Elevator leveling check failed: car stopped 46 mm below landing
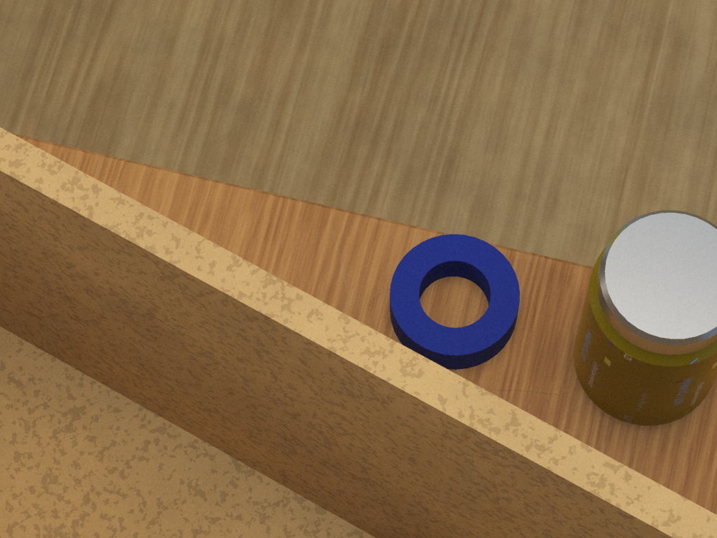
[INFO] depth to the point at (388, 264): 961 mm
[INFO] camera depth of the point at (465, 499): 781 mm
